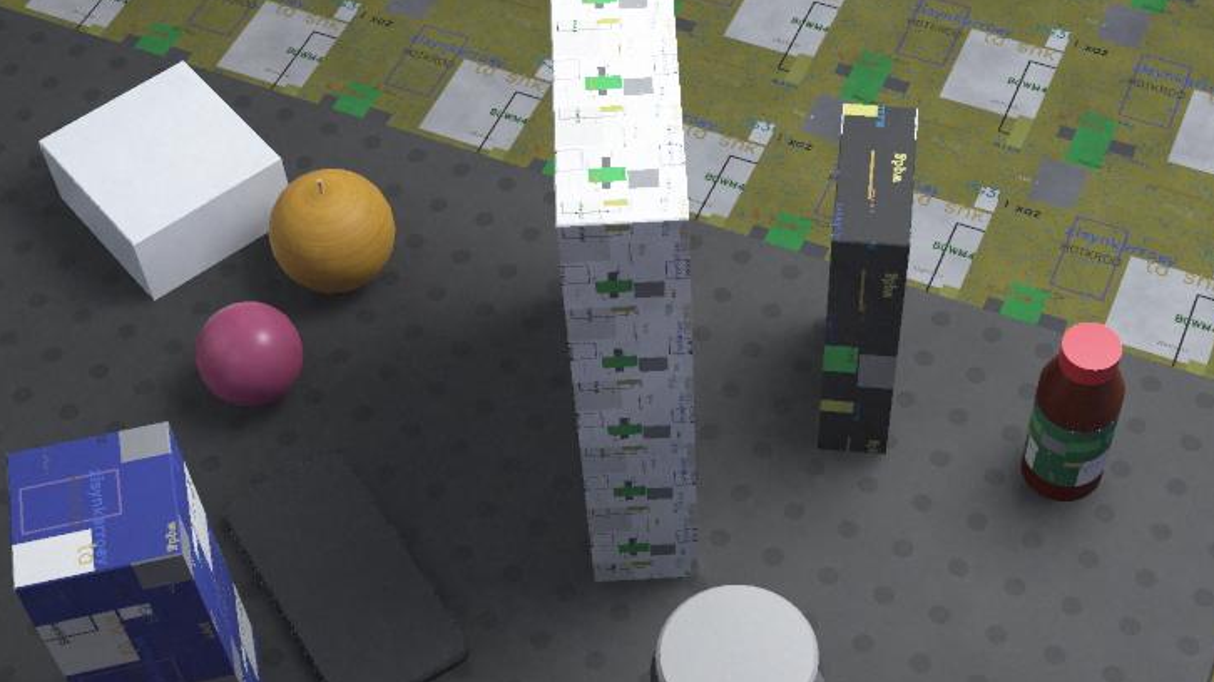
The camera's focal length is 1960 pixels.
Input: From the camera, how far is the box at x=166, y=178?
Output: 1140 mm.
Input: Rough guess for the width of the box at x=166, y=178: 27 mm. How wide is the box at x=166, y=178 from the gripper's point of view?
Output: 111 mm.
